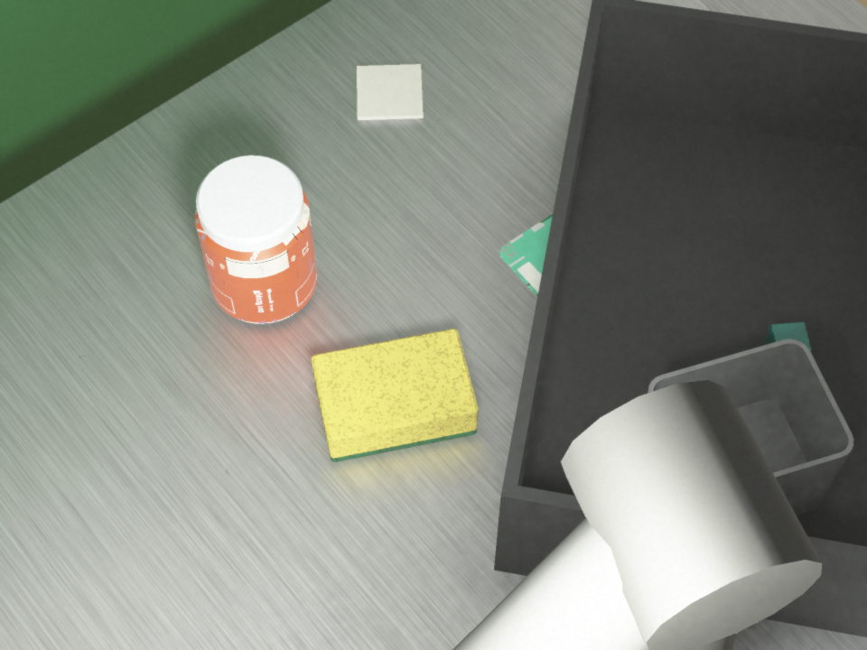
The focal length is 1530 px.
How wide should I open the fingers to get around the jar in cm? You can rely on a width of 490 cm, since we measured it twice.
That 490 cm doesn't fit this picture. I'd estimate 7.5 cm.
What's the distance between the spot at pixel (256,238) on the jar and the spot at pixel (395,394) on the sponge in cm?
About 14 cm
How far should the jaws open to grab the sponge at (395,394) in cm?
About 7.4 cm
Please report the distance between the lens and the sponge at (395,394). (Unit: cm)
About 103.3 cm
